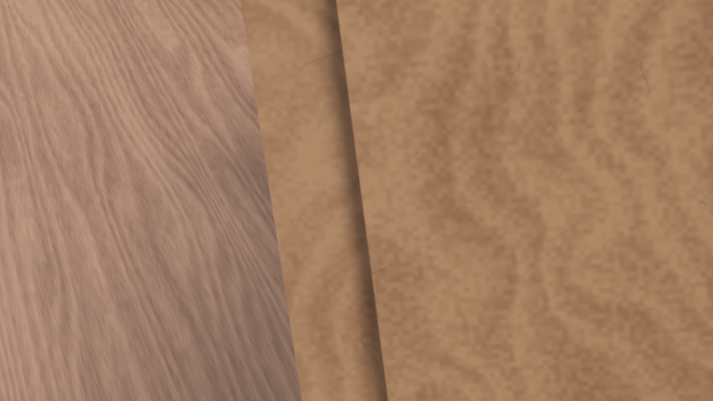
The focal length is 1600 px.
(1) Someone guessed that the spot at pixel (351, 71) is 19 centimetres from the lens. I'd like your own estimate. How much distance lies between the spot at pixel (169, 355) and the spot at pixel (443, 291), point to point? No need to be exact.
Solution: 22 centimetres
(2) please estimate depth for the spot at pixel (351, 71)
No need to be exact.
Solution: 23 centimetres
